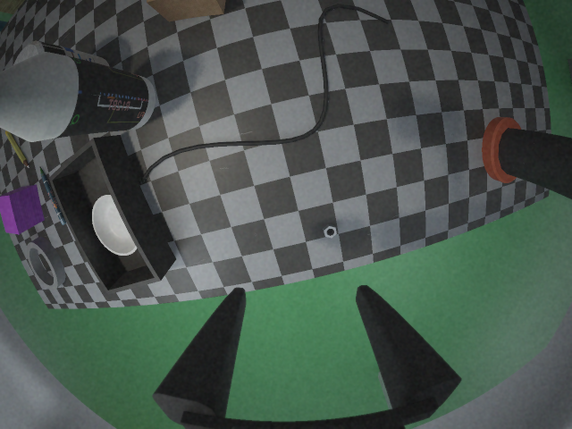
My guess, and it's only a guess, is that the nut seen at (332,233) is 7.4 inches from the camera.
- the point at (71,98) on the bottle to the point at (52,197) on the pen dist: 9.9 inches.
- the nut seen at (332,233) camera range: 10.1 inches.
